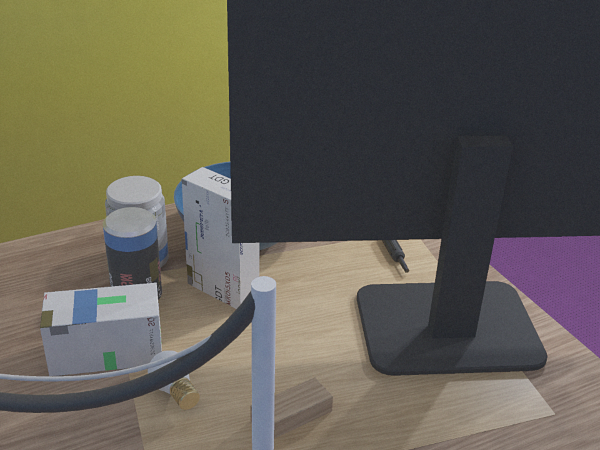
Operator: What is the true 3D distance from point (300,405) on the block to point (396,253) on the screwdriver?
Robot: 0.334 m.
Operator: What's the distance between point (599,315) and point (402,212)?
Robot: 1.806 m.
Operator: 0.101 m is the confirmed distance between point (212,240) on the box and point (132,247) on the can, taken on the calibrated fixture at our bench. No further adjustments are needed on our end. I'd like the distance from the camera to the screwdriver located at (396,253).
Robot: 1.153 m.
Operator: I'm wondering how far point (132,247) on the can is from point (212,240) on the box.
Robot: 0.101 m.
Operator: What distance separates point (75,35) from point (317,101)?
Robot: 0.623 m.
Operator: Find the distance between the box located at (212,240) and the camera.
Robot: 1.031 m.
